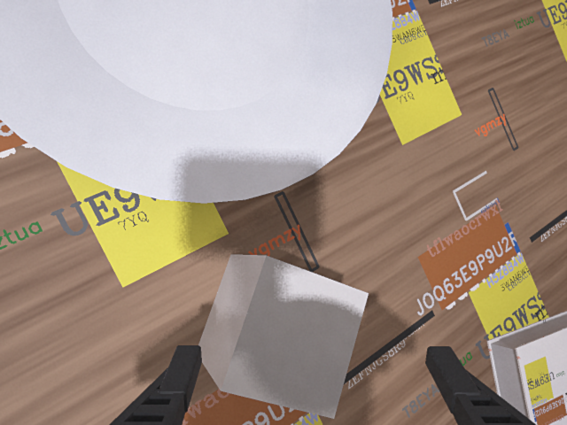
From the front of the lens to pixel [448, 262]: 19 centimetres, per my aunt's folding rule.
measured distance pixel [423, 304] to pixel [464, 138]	9 centimetres
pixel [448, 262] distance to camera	19 centimetres
